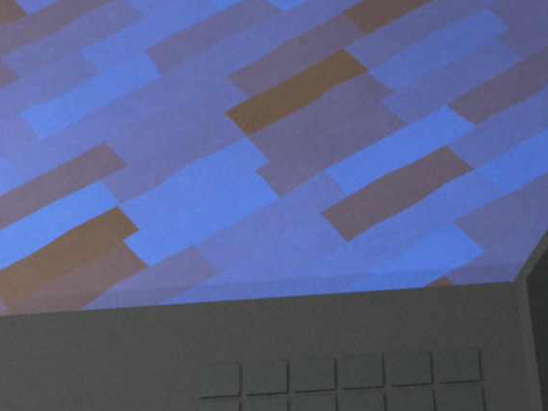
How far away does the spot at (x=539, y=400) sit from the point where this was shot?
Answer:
734mm
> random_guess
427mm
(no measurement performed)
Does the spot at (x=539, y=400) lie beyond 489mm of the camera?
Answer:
Yes
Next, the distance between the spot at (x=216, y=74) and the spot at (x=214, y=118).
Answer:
31mm
